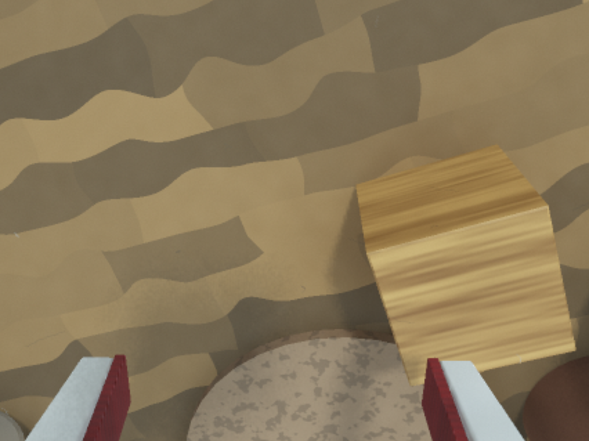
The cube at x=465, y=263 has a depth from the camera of 12.4cm.
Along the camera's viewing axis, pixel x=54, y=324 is 18.1cm out.
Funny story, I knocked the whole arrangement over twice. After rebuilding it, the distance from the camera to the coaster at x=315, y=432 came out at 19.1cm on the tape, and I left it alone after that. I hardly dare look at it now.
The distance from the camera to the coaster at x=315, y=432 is 19.1cm.
